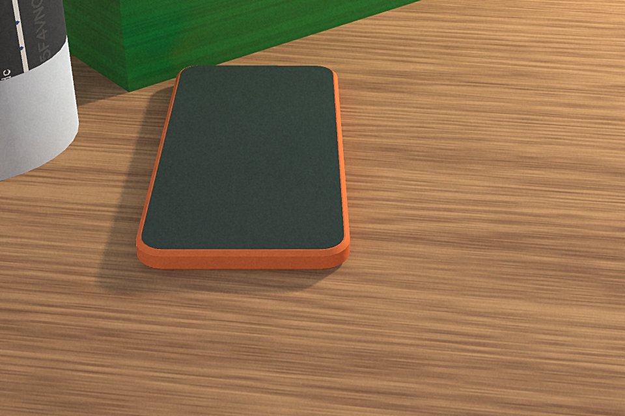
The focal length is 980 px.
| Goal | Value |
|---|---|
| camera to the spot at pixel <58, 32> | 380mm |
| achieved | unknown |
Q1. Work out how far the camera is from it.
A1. around 374mm

